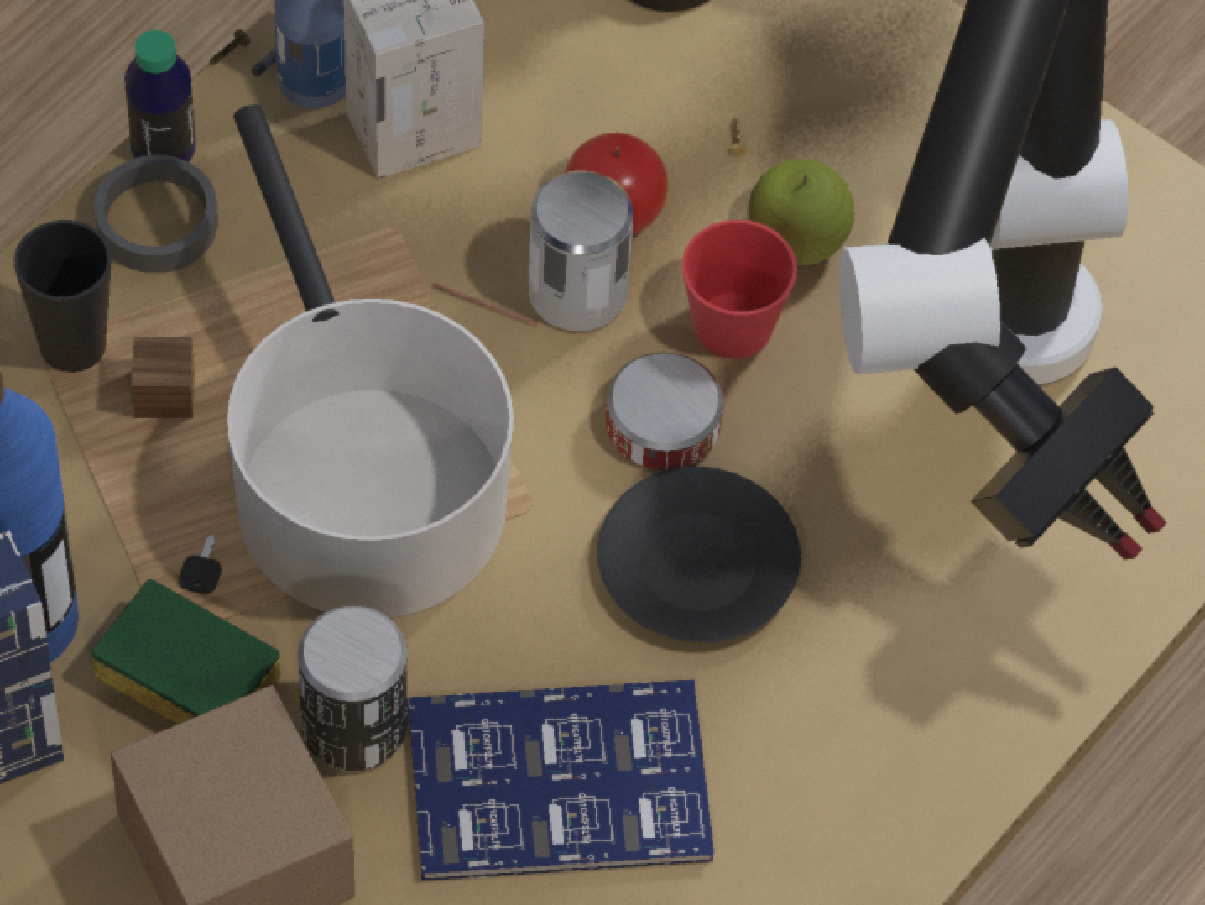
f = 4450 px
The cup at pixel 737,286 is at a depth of 3.32 m.
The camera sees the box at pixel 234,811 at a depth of 2.98 m.
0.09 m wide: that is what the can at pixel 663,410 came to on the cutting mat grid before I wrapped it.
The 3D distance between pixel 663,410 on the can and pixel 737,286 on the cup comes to 0.15 m.
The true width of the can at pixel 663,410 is 0.09 m.
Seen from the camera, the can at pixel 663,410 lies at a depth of 3.46 m.
